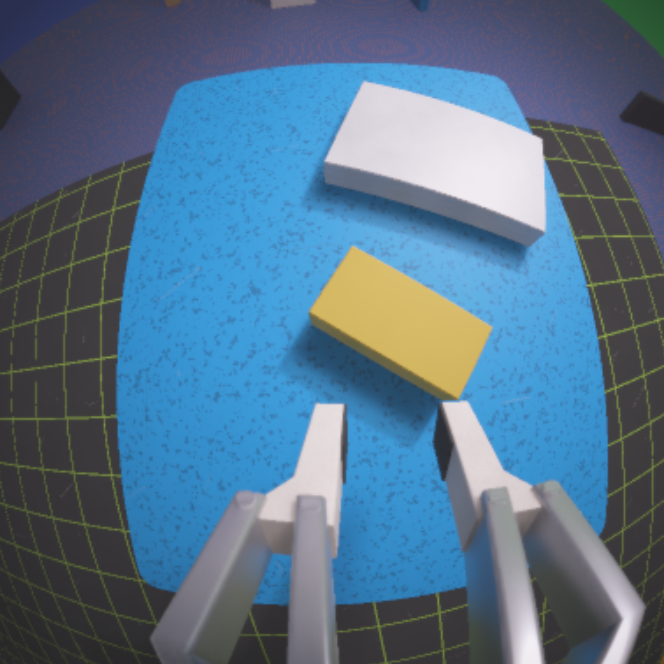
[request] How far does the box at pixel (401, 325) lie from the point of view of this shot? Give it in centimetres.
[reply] 15.7 centimeters.
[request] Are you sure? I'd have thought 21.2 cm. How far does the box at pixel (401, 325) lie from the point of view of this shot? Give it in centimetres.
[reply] 15.7 centimeters.
